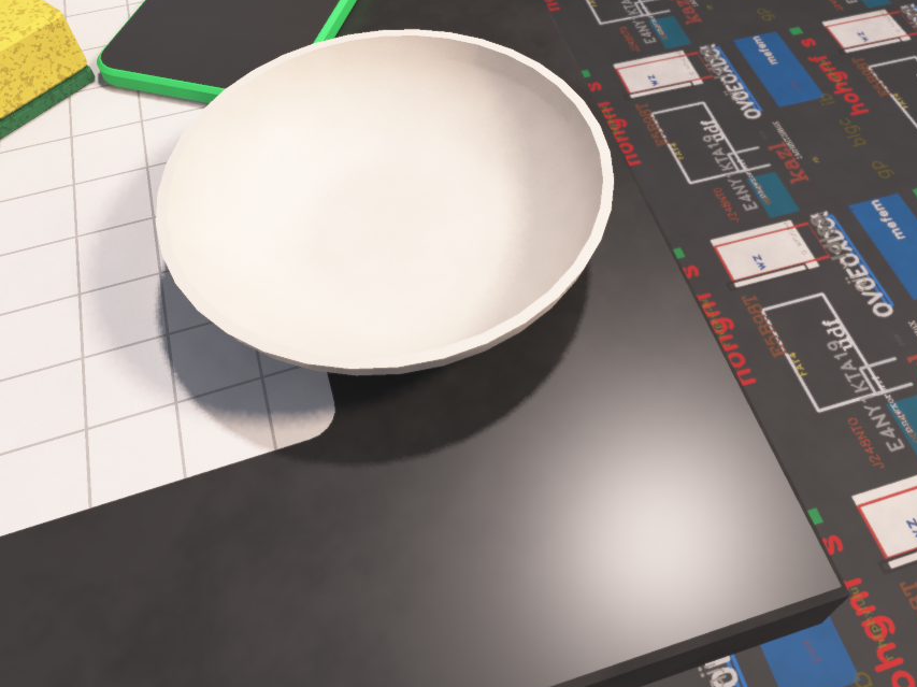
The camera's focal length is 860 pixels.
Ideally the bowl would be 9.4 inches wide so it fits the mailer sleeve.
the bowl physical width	4.9 inches
